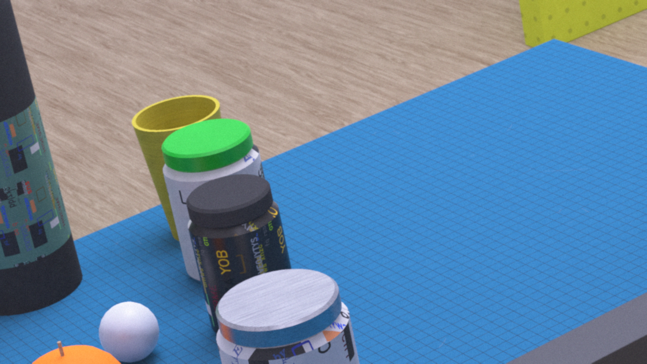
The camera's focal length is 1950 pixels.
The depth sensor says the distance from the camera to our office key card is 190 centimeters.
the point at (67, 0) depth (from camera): 524.6 centimeters
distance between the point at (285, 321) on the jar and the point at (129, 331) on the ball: 24.8 centimeters
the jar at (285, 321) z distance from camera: 114.6 centimeters
